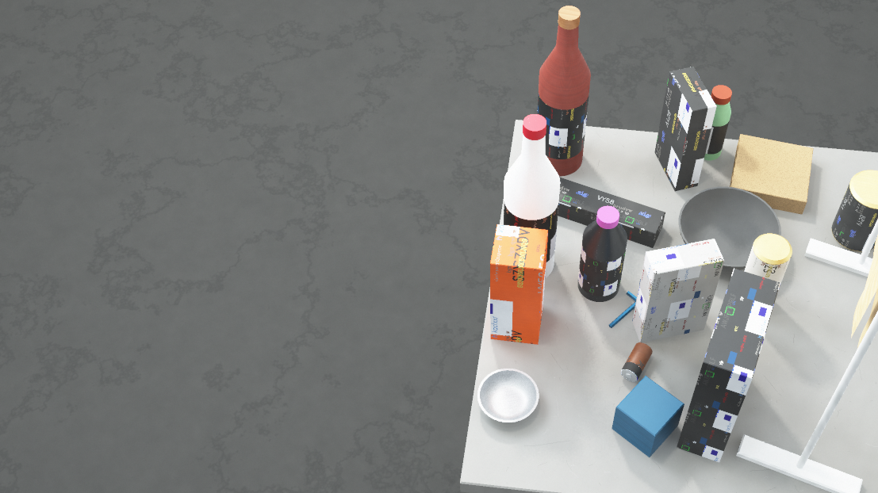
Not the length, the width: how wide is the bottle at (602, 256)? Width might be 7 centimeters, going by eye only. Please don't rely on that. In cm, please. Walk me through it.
Distance from the camera ≈ 146.0 cm
Edges: (582, 250), (624, 257)
Size in the image = sqrt((624 - 582)^2 + (257 - 250)^2) = 43 px
Focal length ≈ 1050 px
Real size = distance from the camera * size in the image / focal length = 146.0 * 43 / 1050 = 6.0 cm
